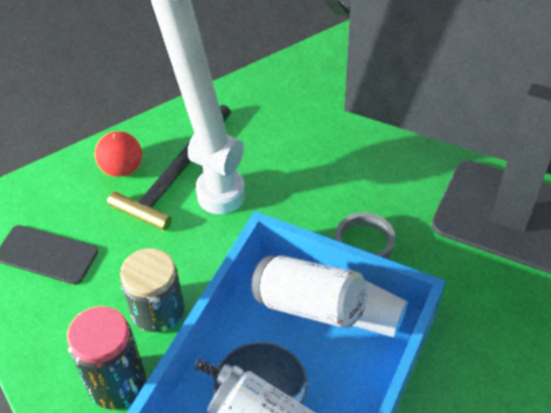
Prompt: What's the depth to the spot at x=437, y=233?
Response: Its depth is about 1271 mm.

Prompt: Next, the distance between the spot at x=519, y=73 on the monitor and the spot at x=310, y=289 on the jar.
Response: Approximately 402 mm.

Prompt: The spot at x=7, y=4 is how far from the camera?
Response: The spot at x=7, y=4 sits about 2894 mm away.

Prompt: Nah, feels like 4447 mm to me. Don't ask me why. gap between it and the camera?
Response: Somewhere near 2894 mm.

